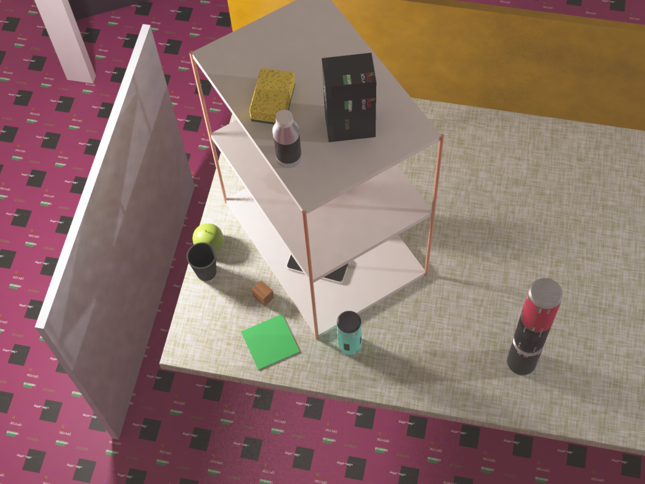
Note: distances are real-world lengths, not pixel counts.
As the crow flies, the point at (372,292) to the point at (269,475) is 0.78m.
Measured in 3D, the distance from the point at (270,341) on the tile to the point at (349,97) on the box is 0.76m.
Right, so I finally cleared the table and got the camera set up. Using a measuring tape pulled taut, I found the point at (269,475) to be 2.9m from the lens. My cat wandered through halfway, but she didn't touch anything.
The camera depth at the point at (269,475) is 2.9m.
